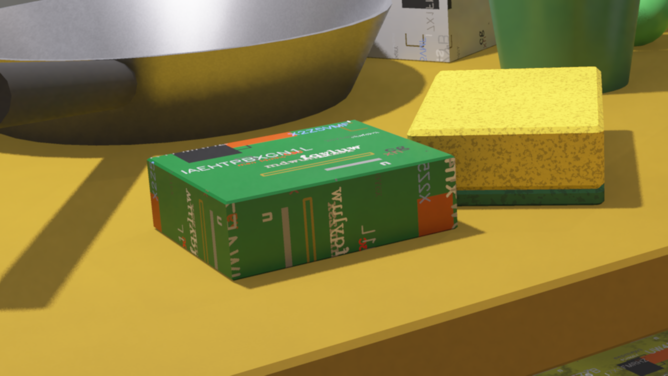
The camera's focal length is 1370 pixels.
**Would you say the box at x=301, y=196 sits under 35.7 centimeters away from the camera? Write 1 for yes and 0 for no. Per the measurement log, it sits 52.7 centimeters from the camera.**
0

